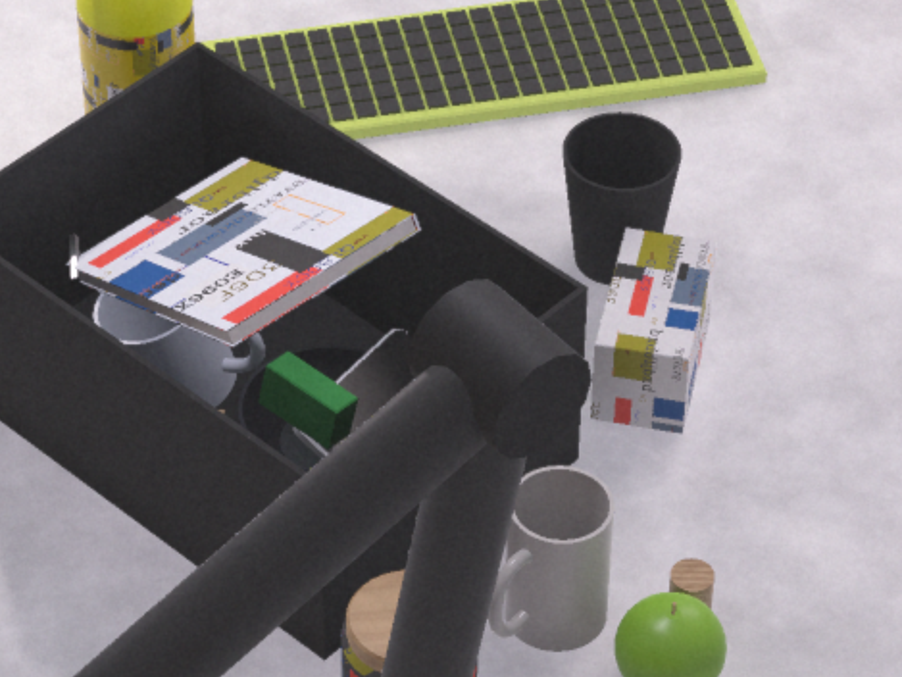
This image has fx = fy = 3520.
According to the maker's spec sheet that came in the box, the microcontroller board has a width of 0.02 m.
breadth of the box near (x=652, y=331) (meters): 0.07
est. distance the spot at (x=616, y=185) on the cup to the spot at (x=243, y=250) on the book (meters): 0.38
